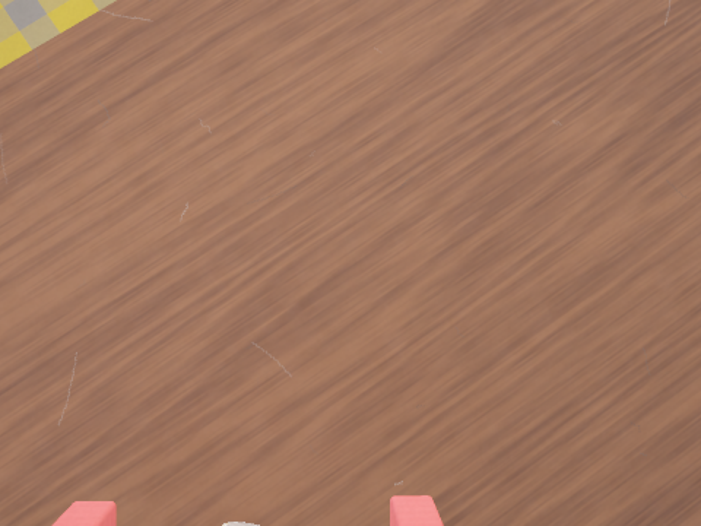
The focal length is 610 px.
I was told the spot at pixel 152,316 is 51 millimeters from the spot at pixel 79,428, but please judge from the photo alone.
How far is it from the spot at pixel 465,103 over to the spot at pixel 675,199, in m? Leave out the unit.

0.062

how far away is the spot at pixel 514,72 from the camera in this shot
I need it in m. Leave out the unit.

0.172

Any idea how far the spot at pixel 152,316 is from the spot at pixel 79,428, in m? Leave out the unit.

0.033

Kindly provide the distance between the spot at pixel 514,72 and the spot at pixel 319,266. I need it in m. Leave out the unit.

0.078

